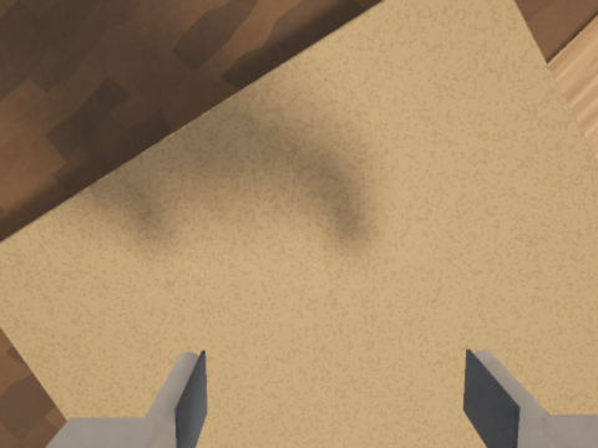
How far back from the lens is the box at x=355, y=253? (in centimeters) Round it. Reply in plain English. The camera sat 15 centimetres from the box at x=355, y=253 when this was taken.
15 centimetres from the camera.
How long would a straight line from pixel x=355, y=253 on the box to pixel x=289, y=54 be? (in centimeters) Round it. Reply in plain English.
7 centimetres
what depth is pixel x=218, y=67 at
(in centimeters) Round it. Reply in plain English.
The depth is 16 centimetres.
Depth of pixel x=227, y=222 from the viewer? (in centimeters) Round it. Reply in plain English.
The depth is 15 centimetres.
